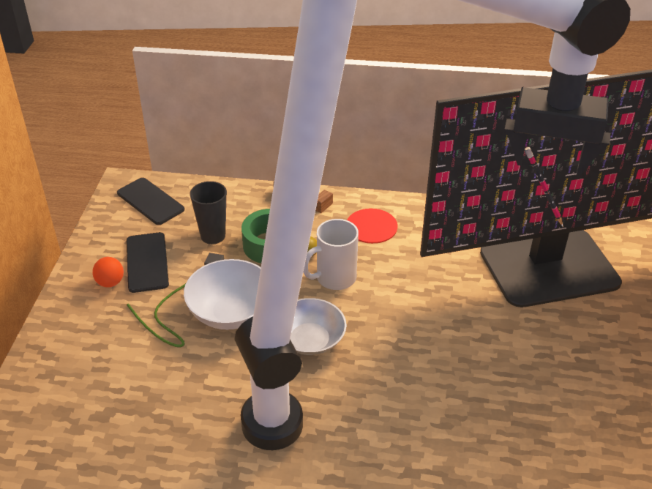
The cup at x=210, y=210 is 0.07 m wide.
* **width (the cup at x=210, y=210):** 0.07 m
